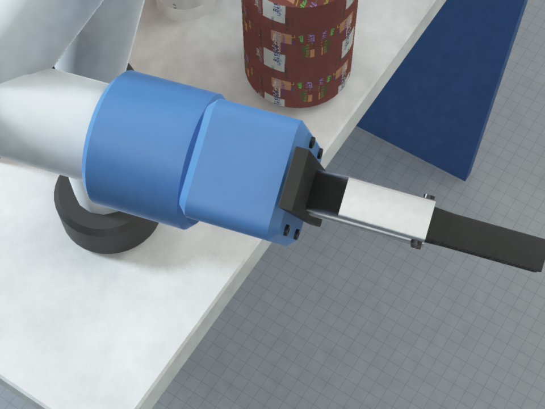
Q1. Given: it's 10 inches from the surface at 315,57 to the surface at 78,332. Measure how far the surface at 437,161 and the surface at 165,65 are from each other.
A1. 32.6 inches.

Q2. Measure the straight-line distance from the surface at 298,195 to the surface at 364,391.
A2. 40.9 inches.

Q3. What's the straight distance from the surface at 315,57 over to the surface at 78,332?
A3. 10 inches.

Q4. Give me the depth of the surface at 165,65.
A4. 29.8 inches.

